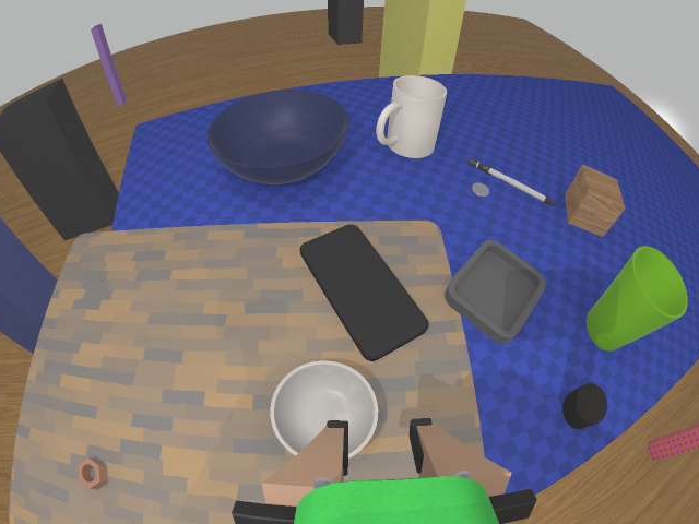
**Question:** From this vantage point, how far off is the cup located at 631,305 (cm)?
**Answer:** It's about 24.7 centimetres away.

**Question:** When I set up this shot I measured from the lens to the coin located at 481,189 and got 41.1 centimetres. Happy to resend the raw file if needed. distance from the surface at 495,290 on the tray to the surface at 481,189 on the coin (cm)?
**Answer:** 14.7 centimetres

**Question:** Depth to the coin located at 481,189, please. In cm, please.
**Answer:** Using the given value, 41.1 centimetres.

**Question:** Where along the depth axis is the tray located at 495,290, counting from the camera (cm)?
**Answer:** 32.6 centimetres from the camera.

